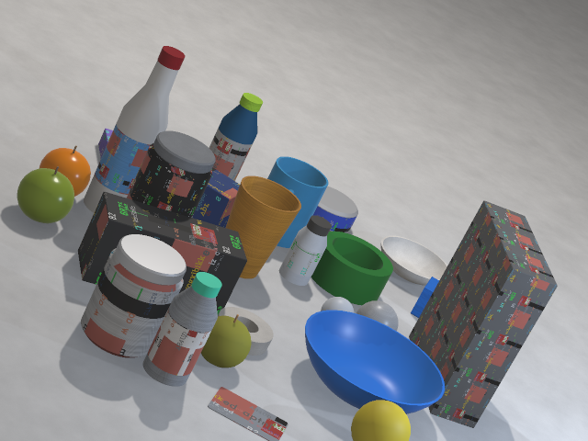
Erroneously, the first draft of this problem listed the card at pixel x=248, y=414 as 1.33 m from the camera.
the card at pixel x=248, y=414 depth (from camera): 1.71 m
